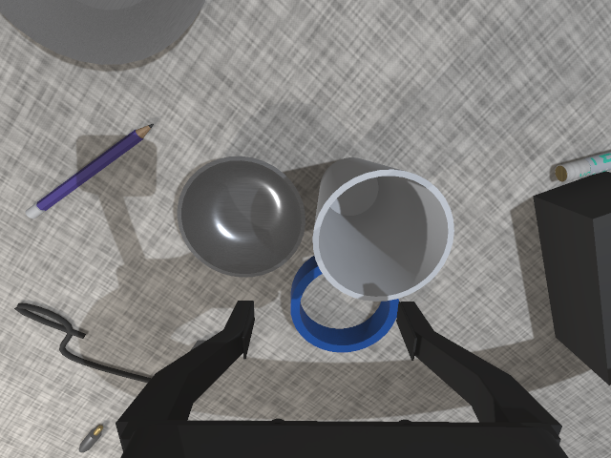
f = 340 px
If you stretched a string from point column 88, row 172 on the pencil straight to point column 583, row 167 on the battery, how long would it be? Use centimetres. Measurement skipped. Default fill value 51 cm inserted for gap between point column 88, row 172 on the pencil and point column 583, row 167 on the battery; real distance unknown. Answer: They're about 38 cm apart.
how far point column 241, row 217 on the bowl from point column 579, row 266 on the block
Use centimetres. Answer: Around 26 cm.
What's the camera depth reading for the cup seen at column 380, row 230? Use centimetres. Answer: It's about 24 cm away.
